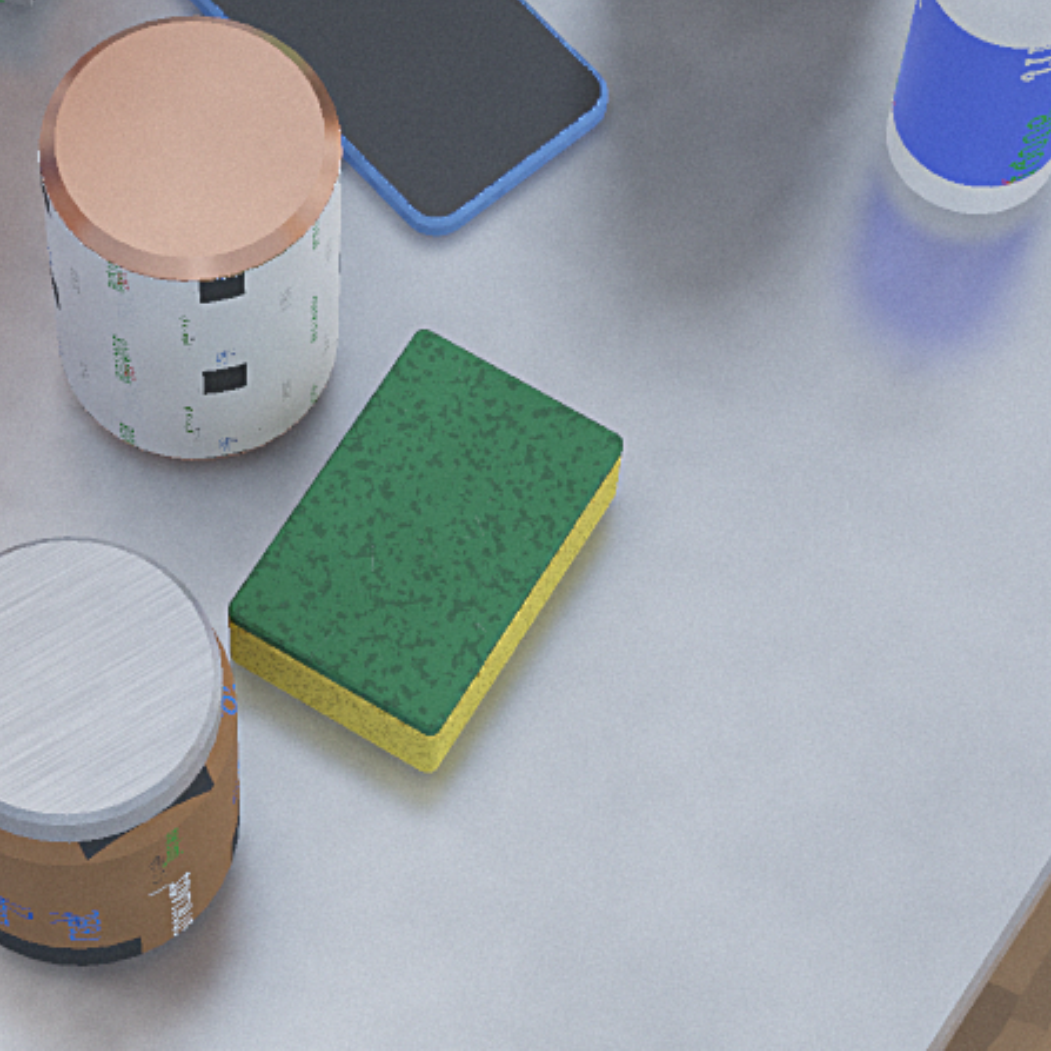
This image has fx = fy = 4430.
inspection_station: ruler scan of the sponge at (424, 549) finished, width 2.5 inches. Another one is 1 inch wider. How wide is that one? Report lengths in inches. 3.5 inches
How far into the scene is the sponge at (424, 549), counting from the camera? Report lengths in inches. 43.1 inches
